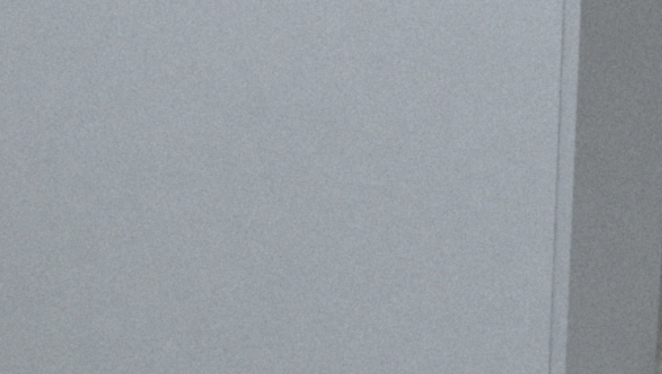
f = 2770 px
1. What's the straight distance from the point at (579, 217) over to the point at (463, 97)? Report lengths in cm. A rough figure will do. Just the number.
8
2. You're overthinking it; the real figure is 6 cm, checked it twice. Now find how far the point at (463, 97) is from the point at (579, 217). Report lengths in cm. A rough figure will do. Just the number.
6
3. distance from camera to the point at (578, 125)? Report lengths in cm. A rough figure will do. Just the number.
86
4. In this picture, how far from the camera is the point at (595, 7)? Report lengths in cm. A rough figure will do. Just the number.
87
